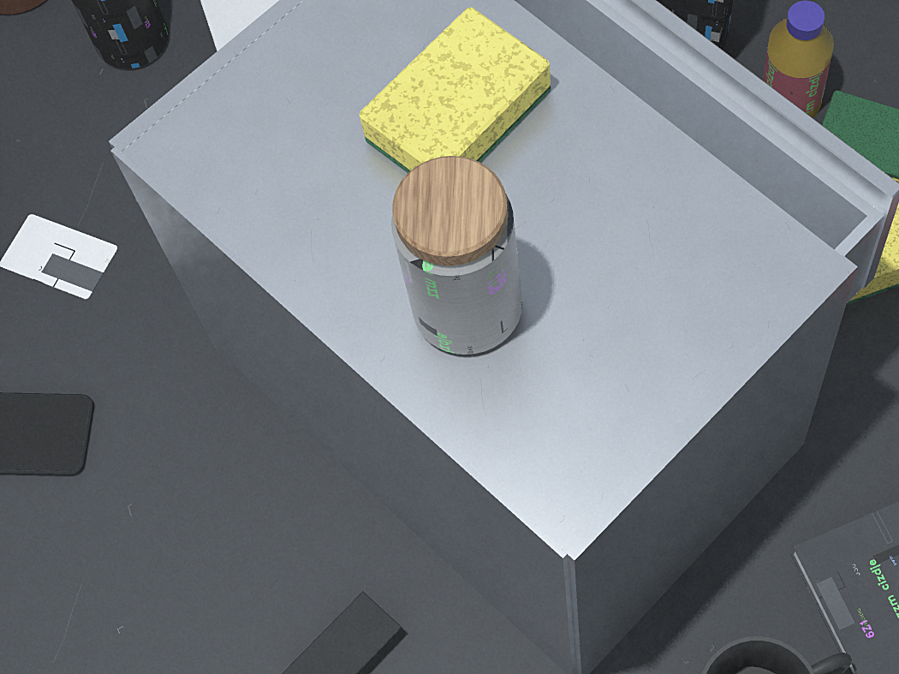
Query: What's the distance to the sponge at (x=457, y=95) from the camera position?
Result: about 106.6 cm
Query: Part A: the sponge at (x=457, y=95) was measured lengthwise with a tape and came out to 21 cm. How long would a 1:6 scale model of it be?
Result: 3.5 cm
